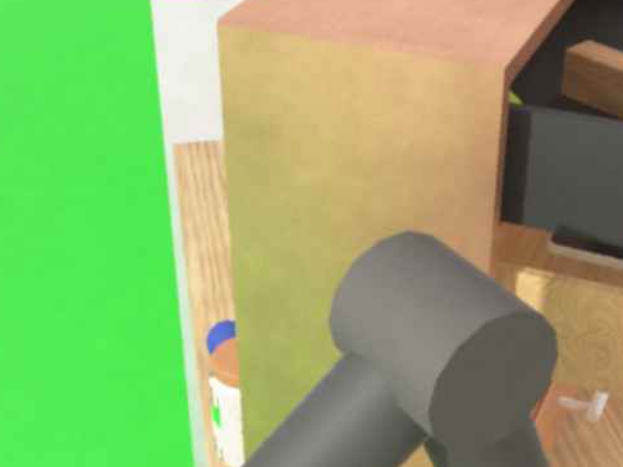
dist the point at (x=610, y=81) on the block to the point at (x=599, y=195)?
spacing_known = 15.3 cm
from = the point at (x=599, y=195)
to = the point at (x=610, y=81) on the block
15.3 cm
